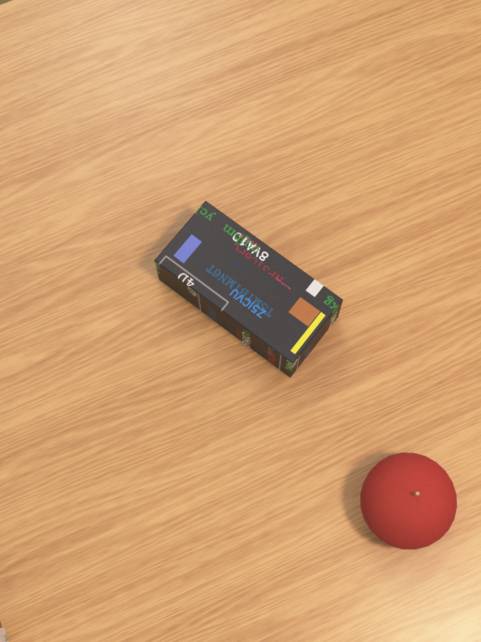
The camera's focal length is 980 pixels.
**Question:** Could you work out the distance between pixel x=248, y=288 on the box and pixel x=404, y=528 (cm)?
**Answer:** 21.6 cm

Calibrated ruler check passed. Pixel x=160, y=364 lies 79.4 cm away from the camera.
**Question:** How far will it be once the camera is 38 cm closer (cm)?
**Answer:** 41.4 cm

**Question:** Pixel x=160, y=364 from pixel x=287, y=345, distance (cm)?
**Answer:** 11.1 cm

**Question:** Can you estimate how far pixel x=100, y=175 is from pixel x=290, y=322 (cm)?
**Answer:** 22.2 cm

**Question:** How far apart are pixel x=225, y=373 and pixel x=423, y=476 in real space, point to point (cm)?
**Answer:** 18.2 cm

